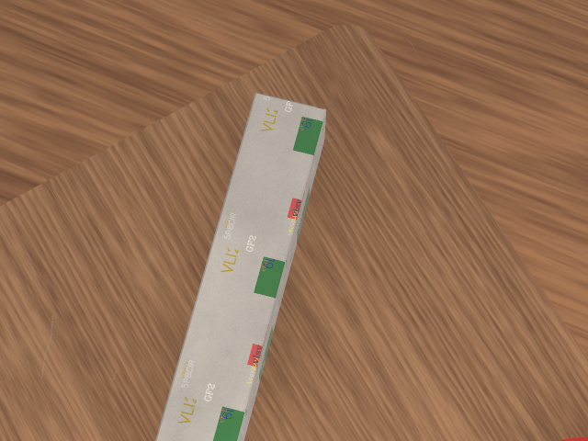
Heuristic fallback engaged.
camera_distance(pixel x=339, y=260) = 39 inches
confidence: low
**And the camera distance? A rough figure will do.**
30 inches

